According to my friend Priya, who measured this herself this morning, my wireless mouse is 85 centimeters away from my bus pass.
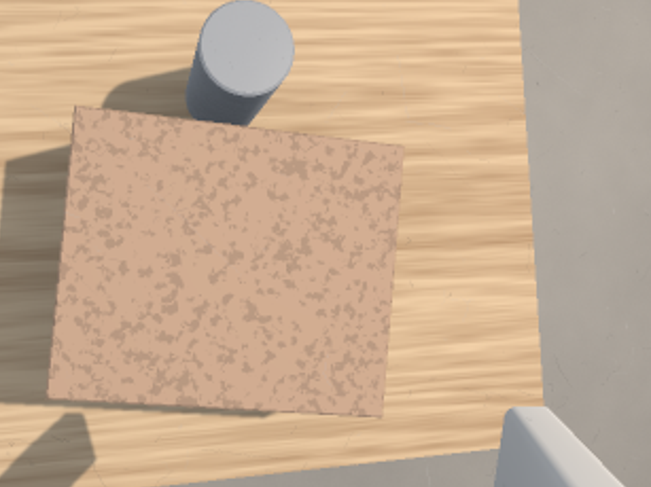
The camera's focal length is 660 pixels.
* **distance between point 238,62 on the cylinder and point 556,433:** 15 centimeters
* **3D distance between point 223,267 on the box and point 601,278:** 20 centimeters
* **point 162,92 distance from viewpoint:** 28 centimeters
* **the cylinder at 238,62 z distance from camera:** 22 centimeters
